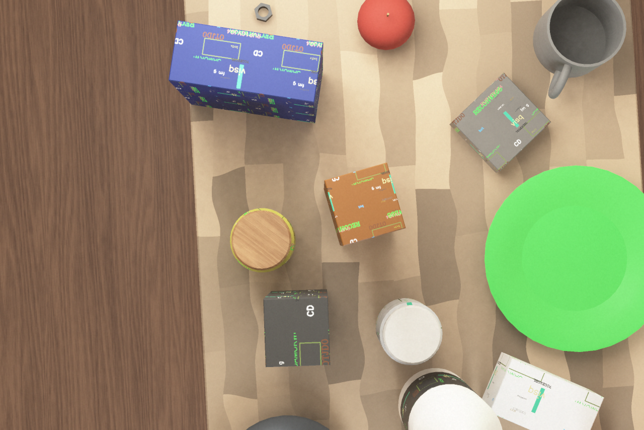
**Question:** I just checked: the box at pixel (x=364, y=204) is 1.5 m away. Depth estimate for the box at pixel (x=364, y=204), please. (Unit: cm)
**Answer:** 150 cm

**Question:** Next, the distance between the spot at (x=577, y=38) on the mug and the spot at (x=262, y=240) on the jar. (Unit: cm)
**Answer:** 57.8 cm

